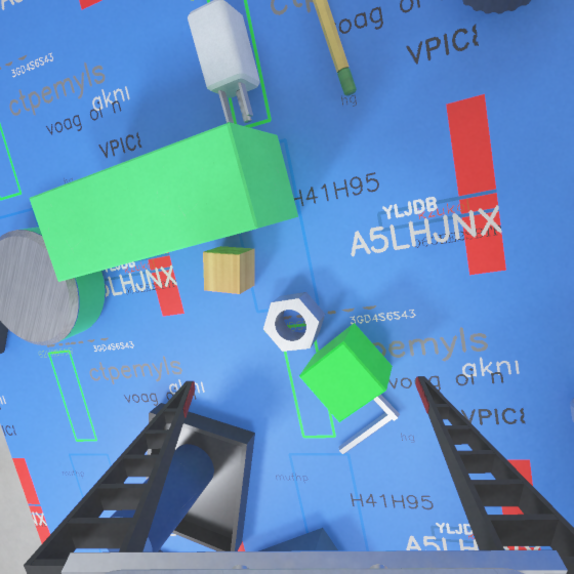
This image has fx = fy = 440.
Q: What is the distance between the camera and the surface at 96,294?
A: 31.9 cm
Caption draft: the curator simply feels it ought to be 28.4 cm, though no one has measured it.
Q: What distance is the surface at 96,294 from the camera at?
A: 31.9 cm
